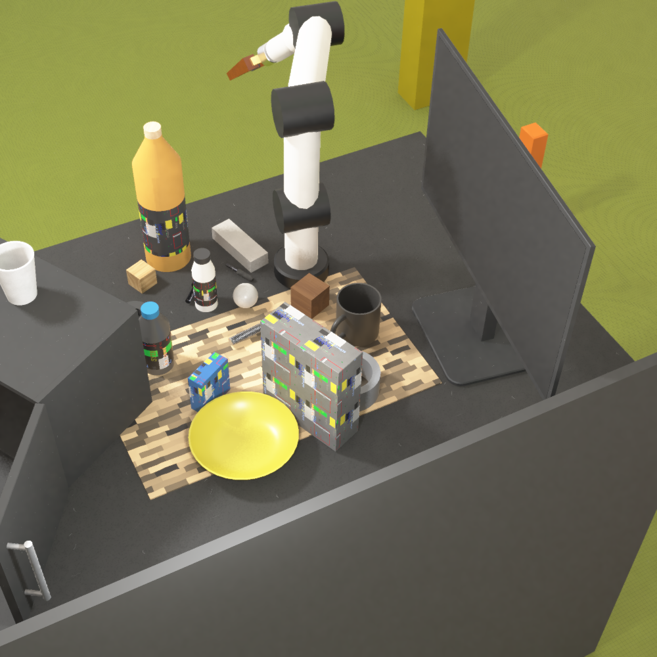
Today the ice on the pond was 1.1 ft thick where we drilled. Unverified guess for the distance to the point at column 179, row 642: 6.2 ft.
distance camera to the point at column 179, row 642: 5 ft
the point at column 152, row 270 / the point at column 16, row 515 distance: 2.2 ft
